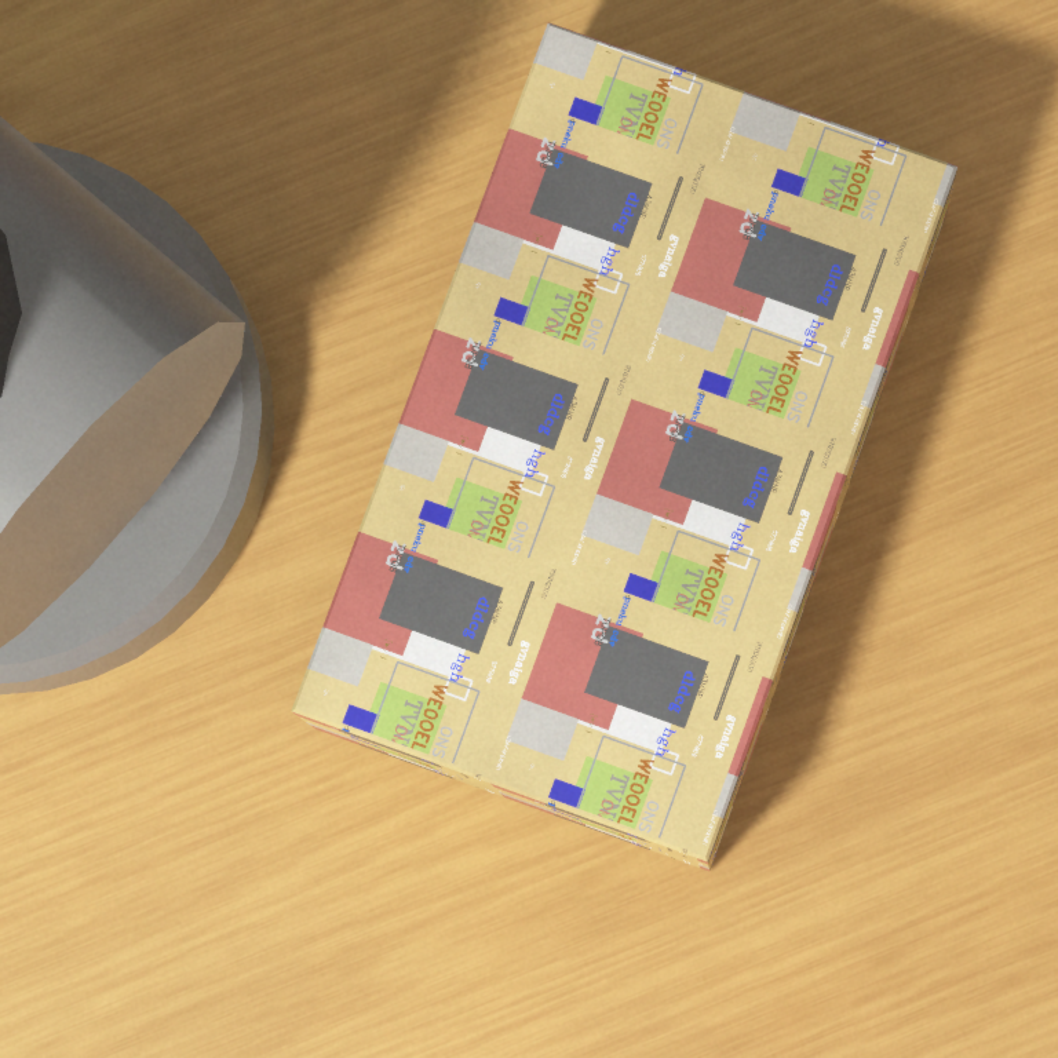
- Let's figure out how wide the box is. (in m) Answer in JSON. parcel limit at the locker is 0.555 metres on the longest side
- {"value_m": 0.102}
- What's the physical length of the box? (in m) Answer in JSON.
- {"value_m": 0.173}
